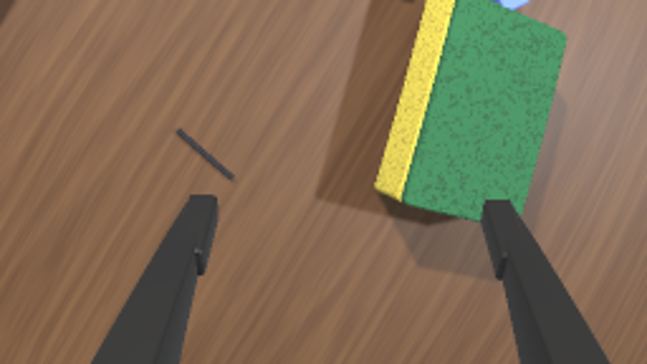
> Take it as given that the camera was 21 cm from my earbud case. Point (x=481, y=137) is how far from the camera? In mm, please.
319 mm
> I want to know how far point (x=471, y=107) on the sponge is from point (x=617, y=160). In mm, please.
151 mm
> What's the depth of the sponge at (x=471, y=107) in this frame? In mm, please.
315 mm
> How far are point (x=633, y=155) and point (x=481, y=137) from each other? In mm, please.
155 mm
